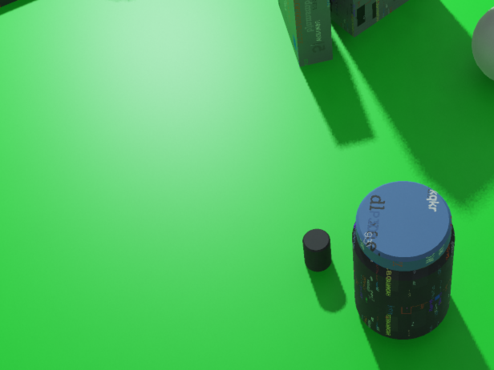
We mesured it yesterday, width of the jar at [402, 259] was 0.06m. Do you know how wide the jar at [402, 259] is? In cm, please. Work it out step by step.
Actual size = 6.0 cm (your figure)
Answer: 6.0 cm
